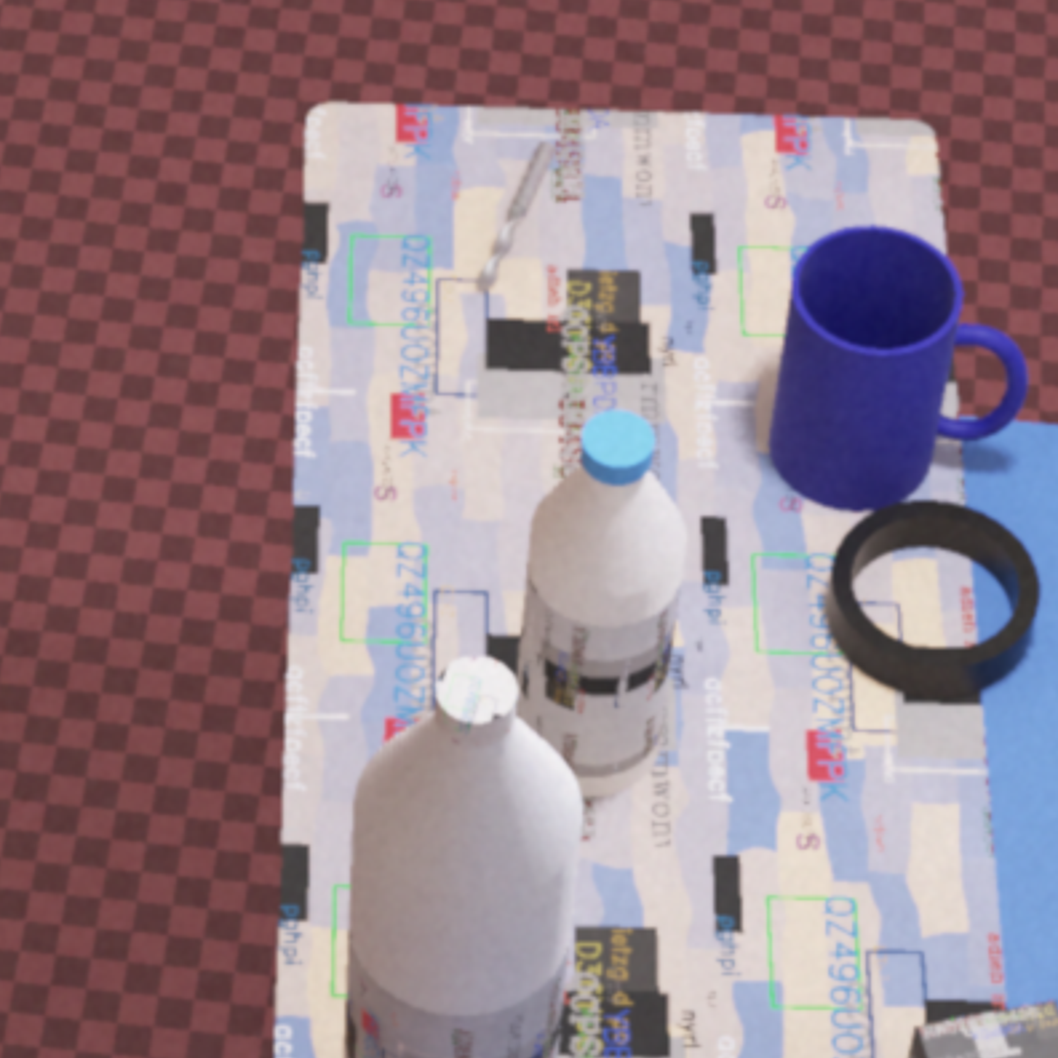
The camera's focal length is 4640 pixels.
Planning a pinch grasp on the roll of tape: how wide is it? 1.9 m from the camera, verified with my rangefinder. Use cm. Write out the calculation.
Distance from the camera = 190.0 cm (your figure)
Edge pixels: (826, 598), (1037, 598)
Size in pixels = 1037 - 826 = 211 px
True size = distance from the camera * size in pixels / focal length = 190.0 * 211 / 4640 = 8.6 cm
